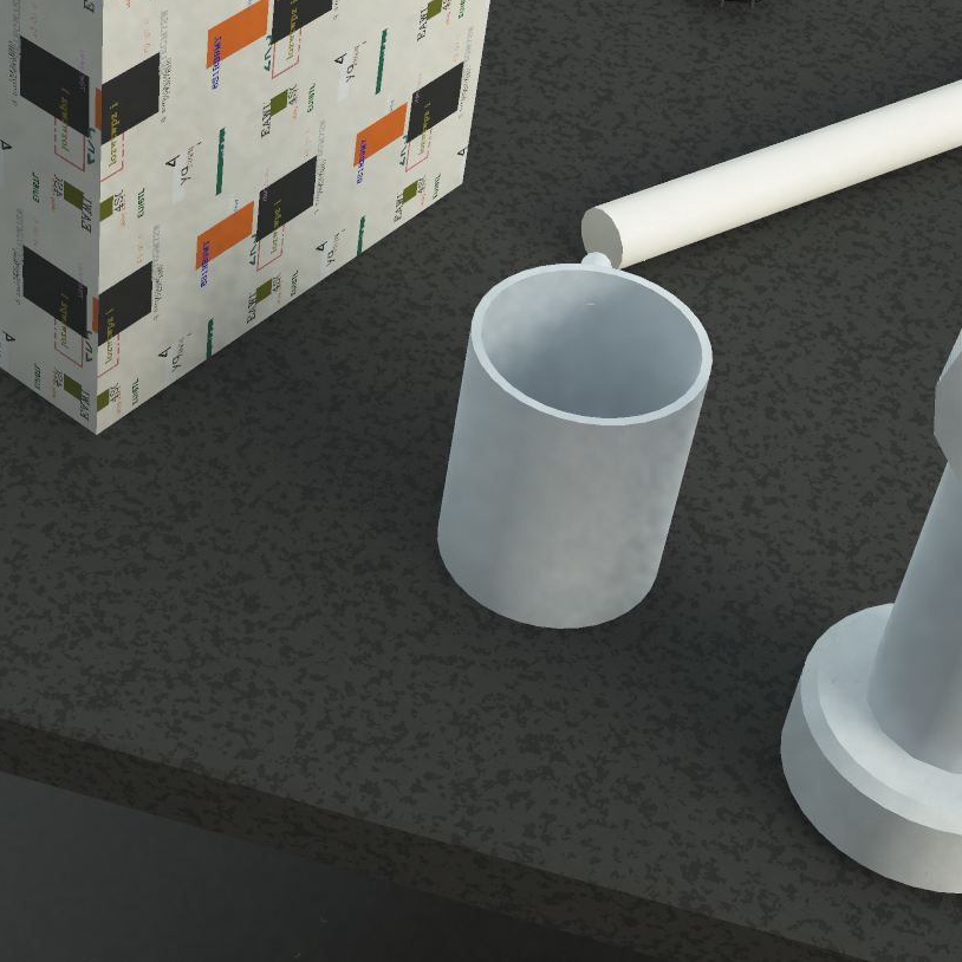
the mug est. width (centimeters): 7
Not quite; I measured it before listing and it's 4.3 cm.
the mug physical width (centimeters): 4.3
